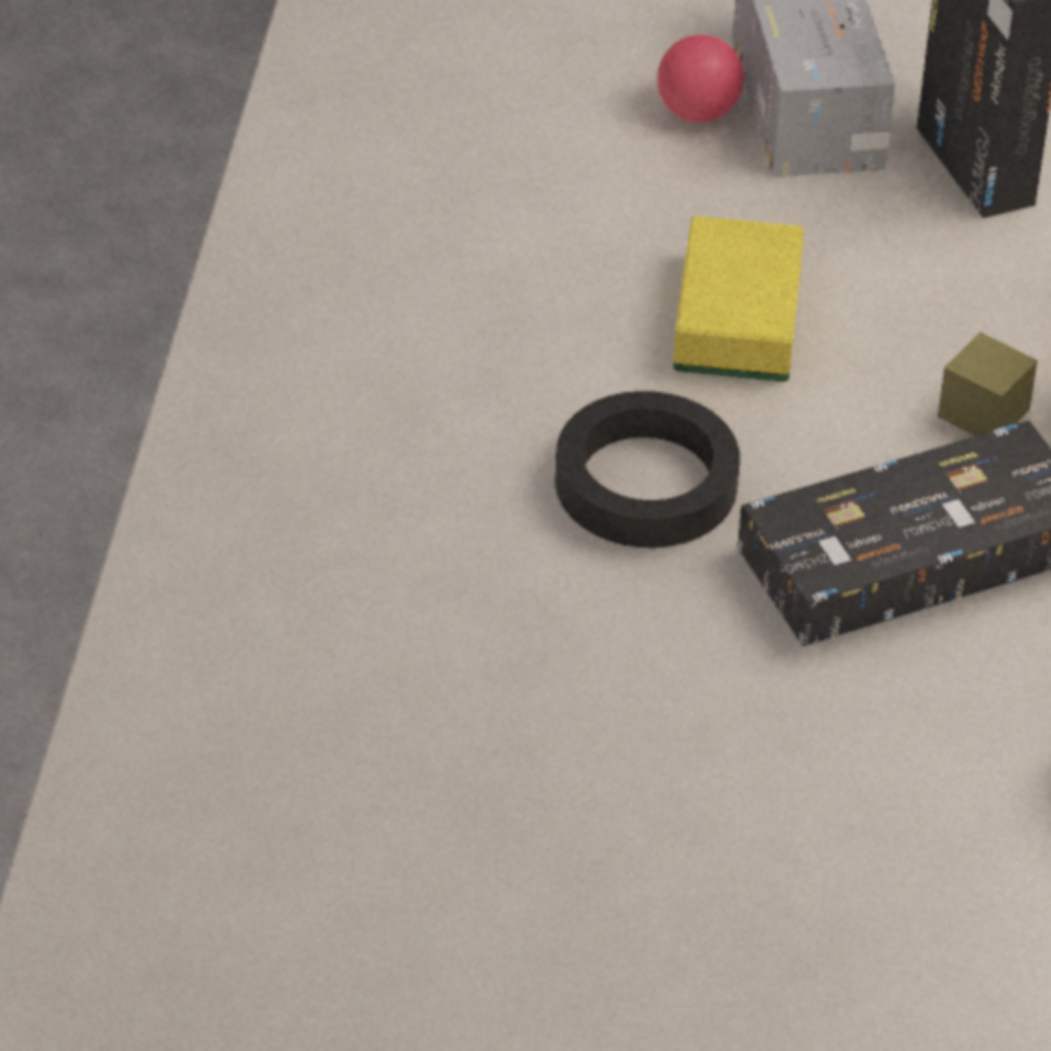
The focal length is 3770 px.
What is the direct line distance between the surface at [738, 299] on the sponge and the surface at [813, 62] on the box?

Roughly 0.2 meters.

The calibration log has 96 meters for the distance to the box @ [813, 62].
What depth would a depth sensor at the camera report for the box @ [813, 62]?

That 96 meters doesn't fit this picture. I'd estimate 2.38 meters.

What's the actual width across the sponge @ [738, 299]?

Roughly 0.07 meters.

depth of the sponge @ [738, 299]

Roughly 2.27 meters.

